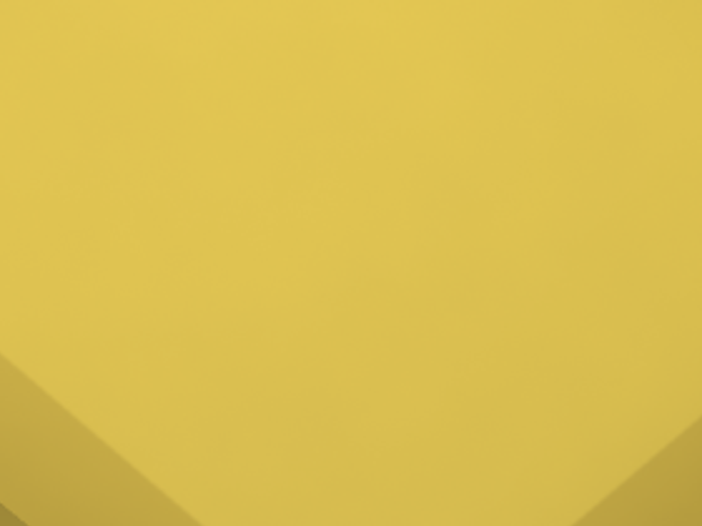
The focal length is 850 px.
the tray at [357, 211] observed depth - 193 millimeters
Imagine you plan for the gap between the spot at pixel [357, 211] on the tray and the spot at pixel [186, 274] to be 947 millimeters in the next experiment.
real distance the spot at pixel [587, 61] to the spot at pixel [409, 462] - 101 millimeters
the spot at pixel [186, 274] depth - 196 millimeters
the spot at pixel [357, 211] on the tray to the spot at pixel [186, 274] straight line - 42 millimeters
